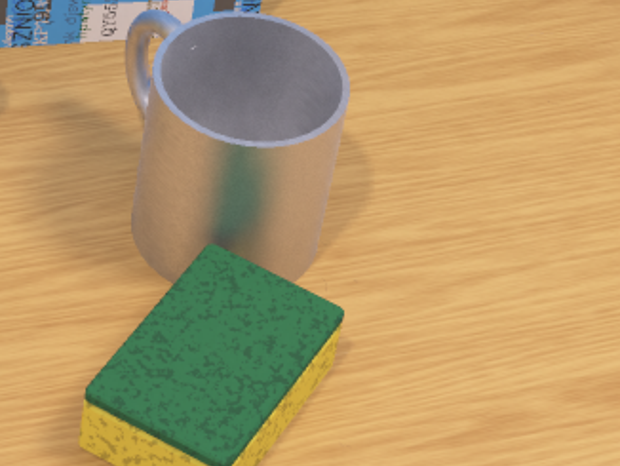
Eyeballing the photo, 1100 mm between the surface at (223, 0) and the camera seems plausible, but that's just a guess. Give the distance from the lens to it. 1172 mm
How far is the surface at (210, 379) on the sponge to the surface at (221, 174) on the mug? 82 mm
